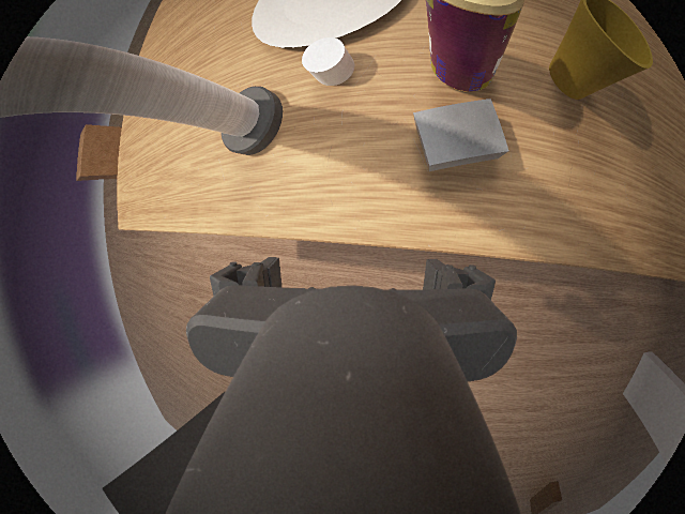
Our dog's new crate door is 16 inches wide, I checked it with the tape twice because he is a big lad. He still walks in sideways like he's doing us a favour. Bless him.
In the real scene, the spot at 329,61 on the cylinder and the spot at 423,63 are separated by 3.8 inches, point to point.
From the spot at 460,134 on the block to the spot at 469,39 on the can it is 3.1 inches.
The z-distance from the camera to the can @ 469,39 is 3.7 inches.
